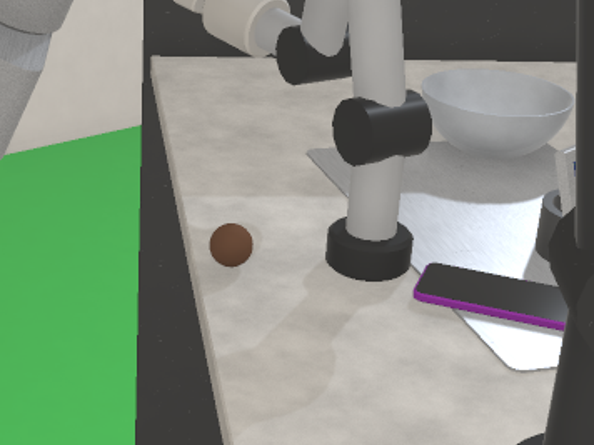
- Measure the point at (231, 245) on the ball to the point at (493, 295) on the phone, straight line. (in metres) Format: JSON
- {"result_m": 0.234}
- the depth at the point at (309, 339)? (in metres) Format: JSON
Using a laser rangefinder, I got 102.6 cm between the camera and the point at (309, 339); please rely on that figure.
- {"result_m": 1.026}
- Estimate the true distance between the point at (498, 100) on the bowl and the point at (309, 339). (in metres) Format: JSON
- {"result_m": 0.597}
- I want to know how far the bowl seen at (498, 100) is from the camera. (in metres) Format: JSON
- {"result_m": 1.52}
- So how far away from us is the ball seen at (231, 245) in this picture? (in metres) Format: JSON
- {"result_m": 1.114}
